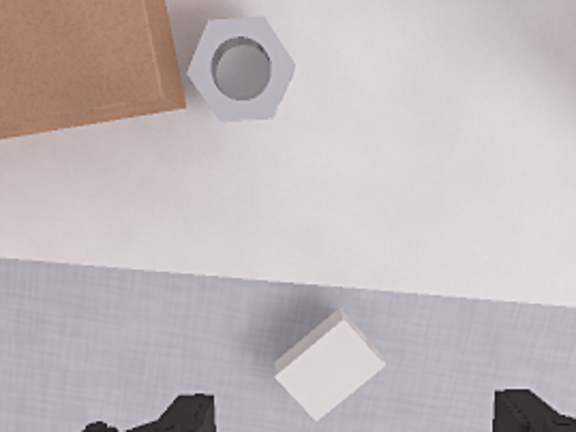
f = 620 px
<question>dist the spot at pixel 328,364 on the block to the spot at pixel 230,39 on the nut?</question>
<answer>12 centimeters</answer>
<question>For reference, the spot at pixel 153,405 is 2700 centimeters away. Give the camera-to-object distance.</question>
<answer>I think there's been a mix-up: it looks like 25.1 centimeters, not 2700 centimeters.</answer>
